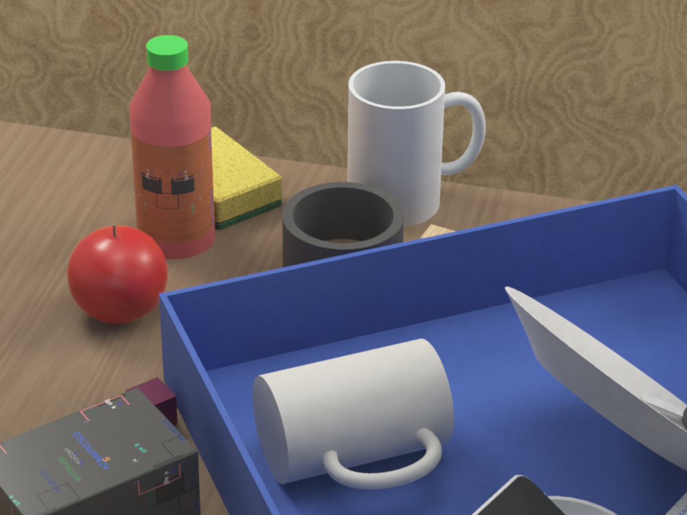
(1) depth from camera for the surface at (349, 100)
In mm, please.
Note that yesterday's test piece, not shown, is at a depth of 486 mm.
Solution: 1457
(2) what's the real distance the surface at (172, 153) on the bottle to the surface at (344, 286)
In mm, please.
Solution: 170
